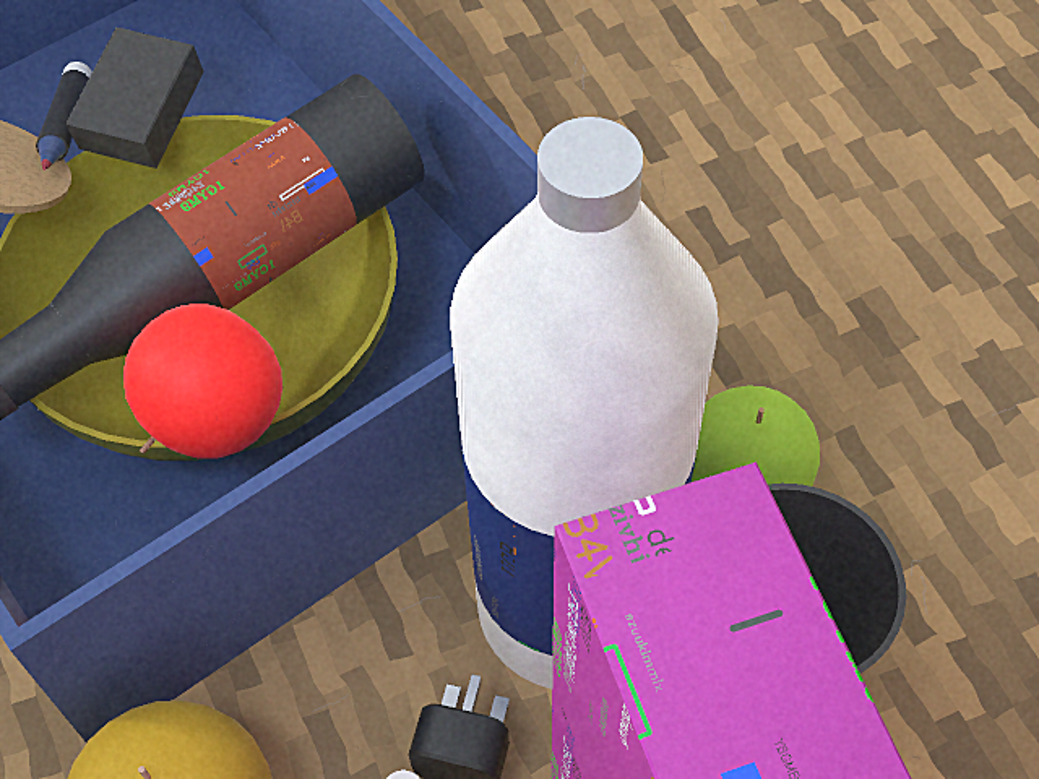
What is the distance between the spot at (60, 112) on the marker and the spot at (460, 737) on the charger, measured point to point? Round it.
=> 37 cm.
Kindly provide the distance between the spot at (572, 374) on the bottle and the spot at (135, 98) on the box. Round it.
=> 37 cm.
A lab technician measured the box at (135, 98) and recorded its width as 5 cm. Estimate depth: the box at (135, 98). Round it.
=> 77 cm.
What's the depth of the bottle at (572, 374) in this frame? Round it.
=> 48 cm.
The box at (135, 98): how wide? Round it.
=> 5 cm.
